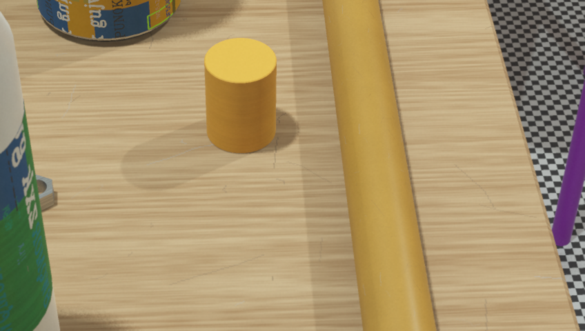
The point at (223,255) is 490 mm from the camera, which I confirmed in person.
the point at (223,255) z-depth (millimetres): 490
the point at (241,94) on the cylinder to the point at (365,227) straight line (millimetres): 78
